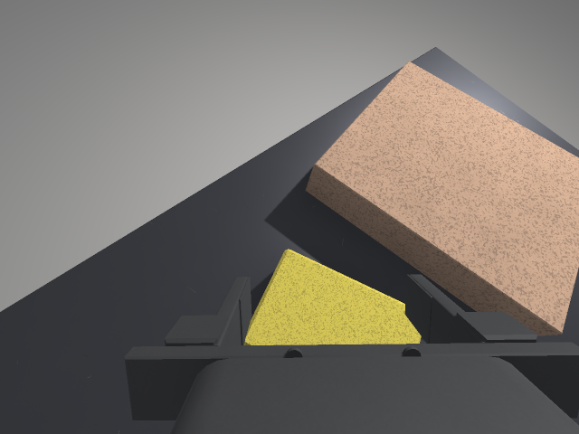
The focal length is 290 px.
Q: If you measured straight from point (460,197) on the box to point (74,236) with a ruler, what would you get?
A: About 1.289 m
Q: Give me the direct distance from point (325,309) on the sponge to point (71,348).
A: About 0.171 m
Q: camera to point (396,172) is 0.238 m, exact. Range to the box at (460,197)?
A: About 0.235 m
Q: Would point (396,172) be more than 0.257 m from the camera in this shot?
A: No
